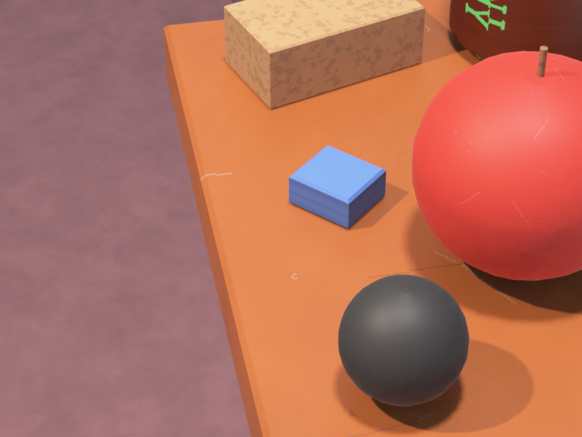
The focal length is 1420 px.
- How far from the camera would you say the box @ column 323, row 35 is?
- 55.2 centimeters.
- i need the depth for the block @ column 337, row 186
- 50.1 centimeters.
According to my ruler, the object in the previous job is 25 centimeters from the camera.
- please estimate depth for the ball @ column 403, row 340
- 41.1 centimeters.
